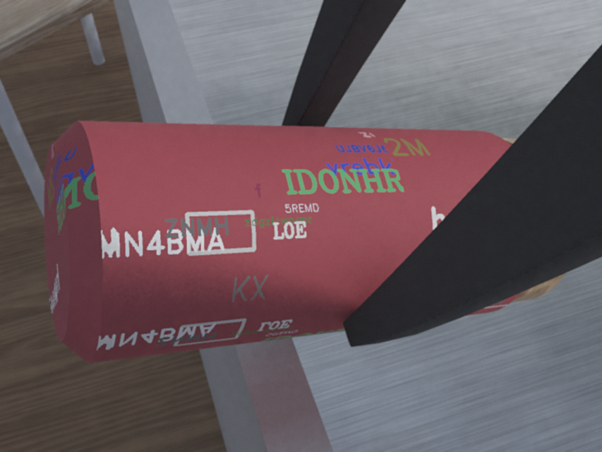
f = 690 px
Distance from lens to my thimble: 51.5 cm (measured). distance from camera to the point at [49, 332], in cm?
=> Somewhere near 124.6 cm.
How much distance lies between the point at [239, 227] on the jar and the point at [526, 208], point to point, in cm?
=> Somewhere around 6.7 cm.
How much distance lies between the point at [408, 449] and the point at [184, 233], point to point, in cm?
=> Looks like 24.8 cm.
